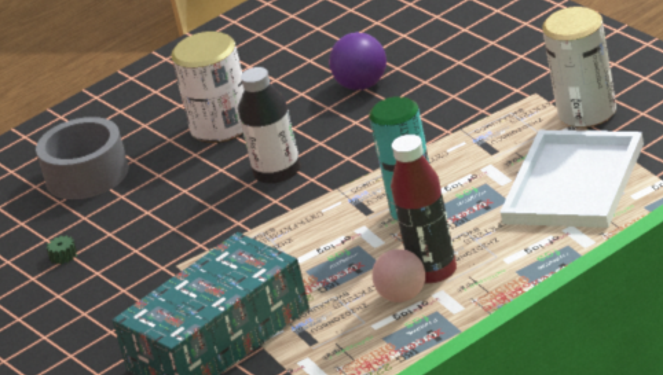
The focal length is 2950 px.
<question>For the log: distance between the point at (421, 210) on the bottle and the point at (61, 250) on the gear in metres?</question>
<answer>roughly 0.44 m</answer>
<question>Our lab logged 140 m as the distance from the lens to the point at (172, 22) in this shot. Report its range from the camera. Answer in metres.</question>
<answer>Roughly 5.13 m. The 140 m figure must have the wrong number or unit.</answer>
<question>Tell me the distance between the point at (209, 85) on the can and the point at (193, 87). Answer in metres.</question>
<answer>roughly 0.02 m</answer>
